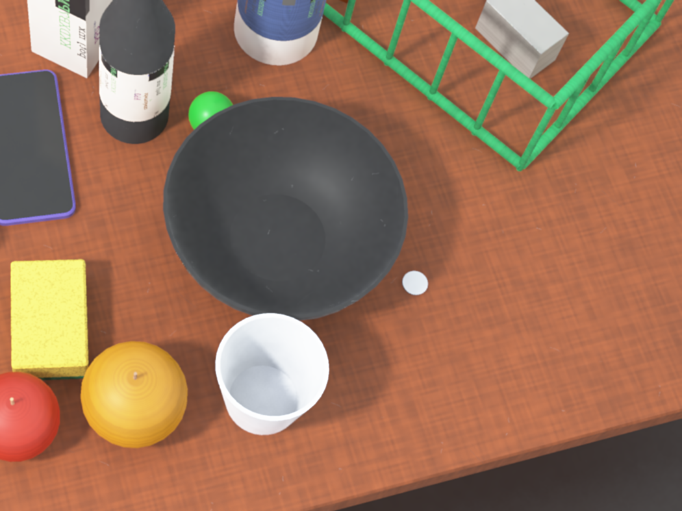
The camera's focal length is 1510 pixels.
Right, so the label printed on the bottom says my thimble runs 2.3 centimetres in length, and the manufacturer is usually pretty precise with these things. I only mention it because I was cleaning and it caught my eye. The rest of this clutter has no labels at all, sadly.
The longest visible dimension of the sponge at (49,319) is 9.6 centimetres.
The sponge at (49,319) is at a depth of 119.6 centimetres.
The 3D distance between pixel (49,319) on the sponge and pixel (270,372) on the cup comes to 18.3 centimetres.
